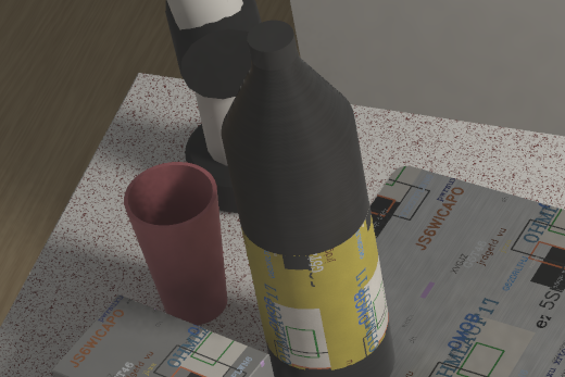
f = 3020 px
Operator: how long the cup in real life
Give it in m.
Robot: 0.11 m
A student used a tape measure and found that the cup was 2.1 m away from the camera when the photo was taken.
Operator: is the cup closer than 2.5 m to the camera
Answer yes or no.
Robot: yes
